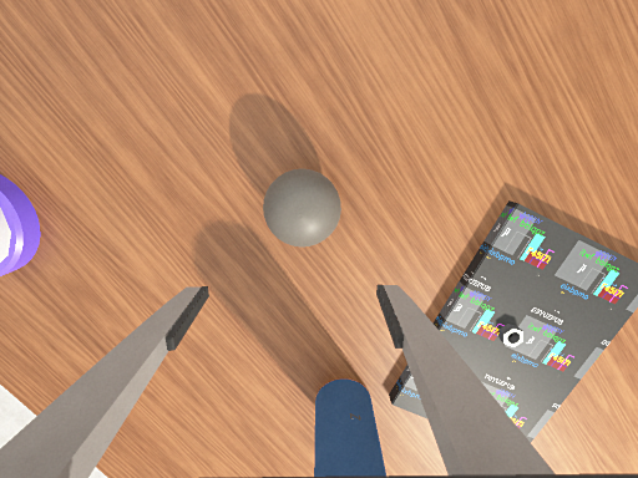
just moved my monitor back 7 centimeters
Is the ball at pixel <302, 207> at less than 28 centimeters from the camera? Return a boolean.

True

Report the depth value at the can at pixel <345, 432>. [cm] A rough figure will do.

That's 26 centimeters.

